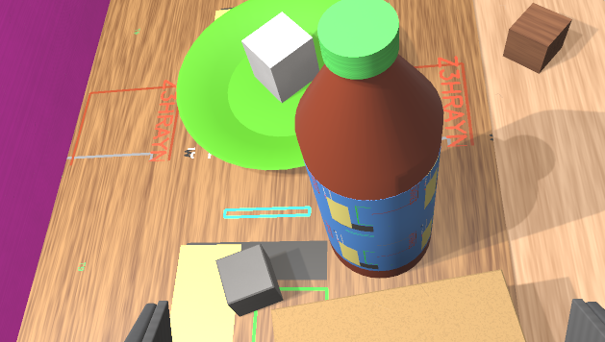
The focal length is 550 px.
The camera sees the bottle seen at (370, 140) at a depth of 23.1 centimeters.
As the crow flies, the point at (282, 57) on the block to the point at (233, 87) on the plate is 6.7 centimeters.
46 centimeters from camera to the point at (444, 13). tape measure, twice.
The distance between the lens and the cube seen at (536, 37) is 40.1 centimeters.
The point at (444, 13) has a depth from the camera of 46 centimeters.
